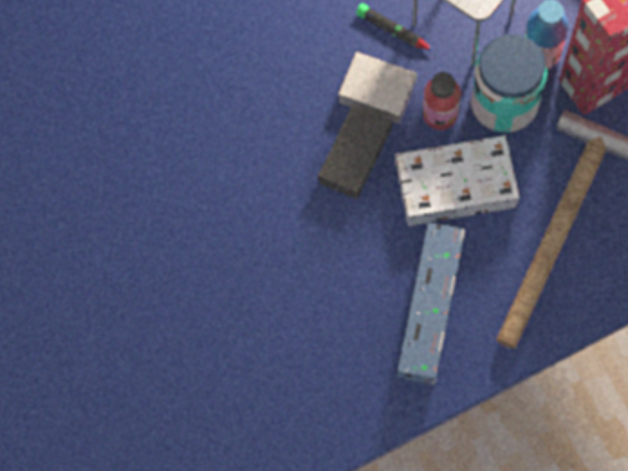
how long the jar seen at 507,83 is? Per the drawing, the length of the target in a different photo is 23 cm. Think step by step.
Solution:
Depth ≈ 159.1 cm
Edges: (495, 128), (520, 36)
Apparent span = √((520 - 495)² + (128 - 36)²) = 95 px
Focal length ≈ 1300 px
Actual span = depth × apparent span / focal length = 159.1 × 95 / 1300 = 11.6 cm
